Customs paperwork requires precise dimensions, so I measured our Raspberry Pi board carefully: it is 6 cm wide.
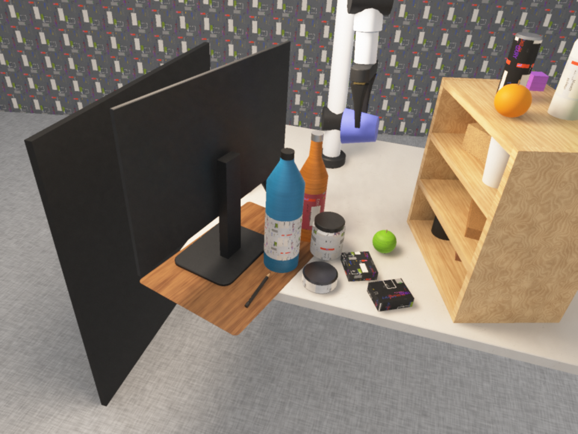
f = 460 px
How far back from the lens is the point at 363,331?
about 195 cm
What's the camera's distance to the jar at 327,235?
about 113 cm
